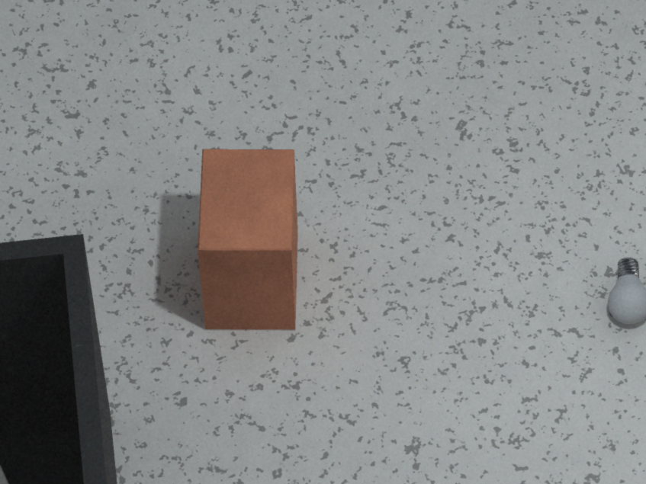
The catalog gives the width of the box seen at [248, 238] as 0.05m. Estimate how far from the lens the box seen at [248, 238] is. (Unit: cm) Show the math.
Physical size = 5.0 cm (your figure)
Endpoints: (198, 238), (297, 239)
Apparent size = √((297 - 198)² + (239 - 238)²) = 99 px
Focal length ≈ 3040 px
Distance from the camera = focal length · physical size / apparent size = 3040 · 5.0 / 99 = 153.5 cm
